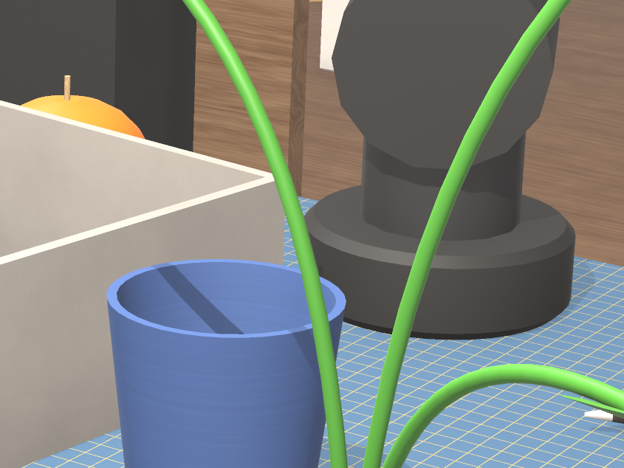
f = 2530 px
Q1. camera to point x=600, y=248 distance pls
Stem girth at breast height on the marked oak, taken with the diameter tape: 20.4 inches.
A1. 127.5 inches.

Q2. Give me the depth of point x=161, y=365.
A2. 28.8 inches.

